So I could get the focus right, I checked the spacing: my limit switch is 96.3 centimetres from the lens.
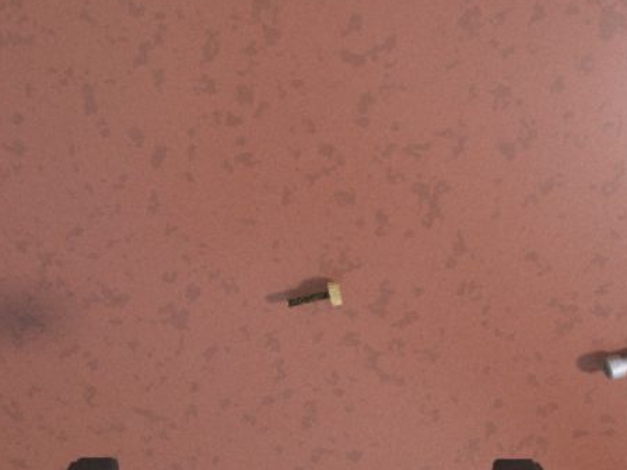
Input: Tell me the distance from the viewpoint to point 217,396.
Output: I'd say 25.9 centimetres.
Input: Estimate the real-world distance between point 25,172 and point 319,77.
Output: I'd say 11.3 centimetres.
